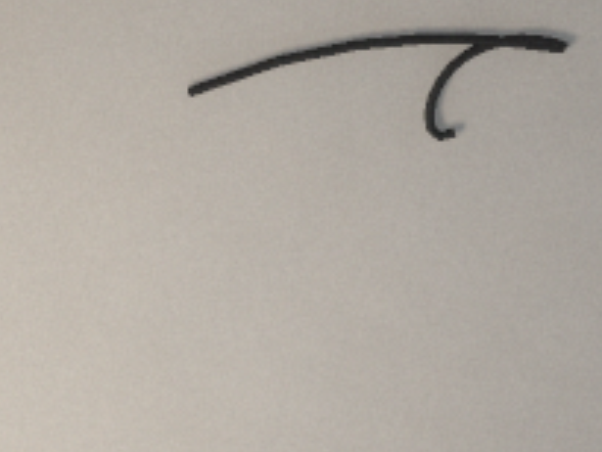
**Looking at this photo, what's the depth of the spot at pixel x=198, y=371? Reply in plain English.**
The spot at pixel x=198, y=371 sits about 45 centimetres away.

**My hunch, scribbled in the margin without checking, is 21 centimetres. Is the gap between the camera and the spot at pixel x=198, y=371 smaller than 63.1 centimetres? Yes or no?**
yes

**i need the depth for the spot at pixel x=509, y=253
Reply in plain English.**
I'd say 41.7 centimetres.

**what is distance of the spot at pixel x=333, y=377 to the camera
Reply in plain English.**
44.8 centimetres from the camera.

